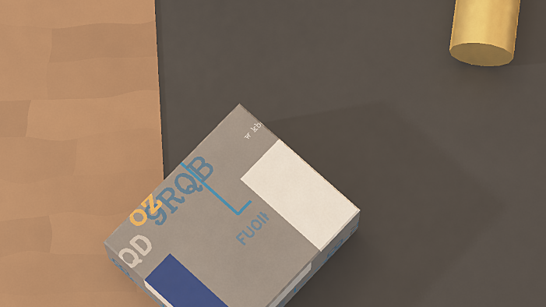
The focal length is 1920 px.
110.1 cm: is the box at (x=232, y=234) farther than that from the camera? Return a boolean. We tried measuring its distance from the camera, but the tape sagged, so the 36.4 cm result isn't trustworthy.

False.

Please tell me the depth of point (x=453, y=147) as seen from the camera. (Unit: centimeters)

81.3 cm.

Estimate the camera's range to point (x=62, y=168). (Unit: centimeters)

80.9 cm.

